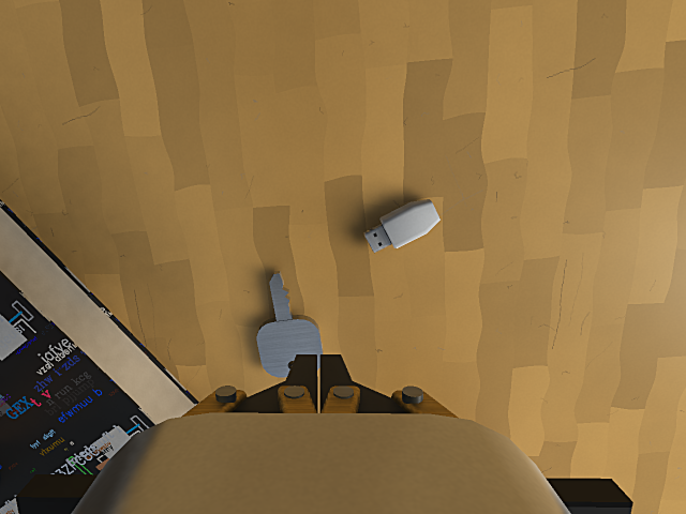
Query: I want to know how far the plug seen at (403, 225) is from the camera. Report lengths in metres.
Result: 0.143 m
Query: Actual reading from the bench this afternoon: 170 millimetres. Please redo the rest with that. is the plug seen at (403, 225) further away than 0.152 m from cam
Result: yes
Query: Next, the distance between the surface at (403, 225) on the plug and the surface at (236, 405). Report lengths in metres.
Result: 0.095 m
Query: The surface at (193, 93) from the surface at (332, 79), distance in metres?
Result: 0.053 m
